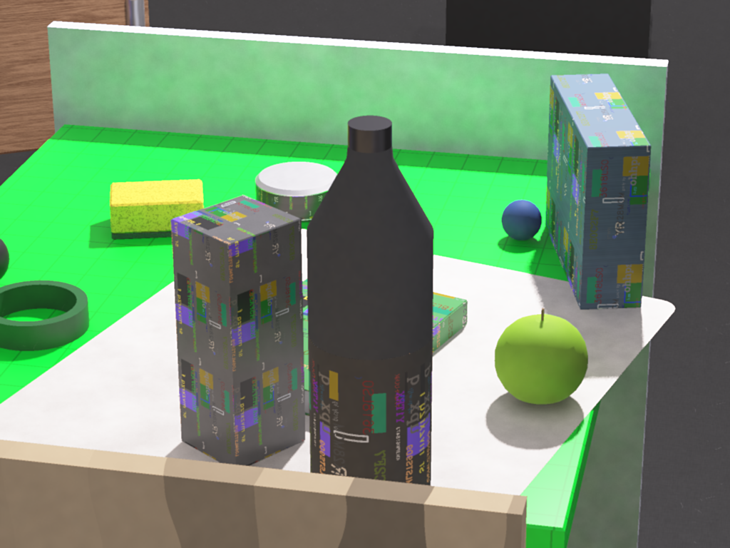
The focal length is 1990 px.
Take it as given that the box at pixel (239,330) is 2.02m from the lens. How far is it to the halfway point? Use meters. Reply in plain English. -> Going by the figure you gave, it's 1.01m.
